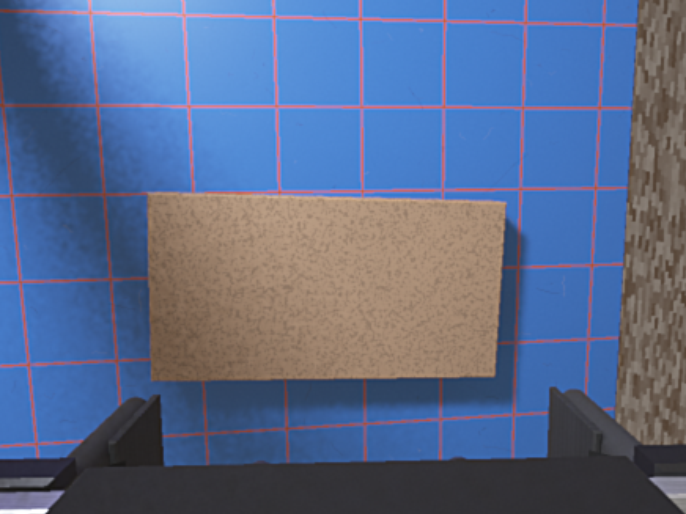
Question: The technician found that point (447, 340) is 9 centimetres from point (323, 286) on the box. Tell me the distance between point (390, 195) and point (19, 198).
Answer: 24 centimetres

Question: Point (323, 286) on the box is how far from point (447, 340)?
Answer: 9 centimetres

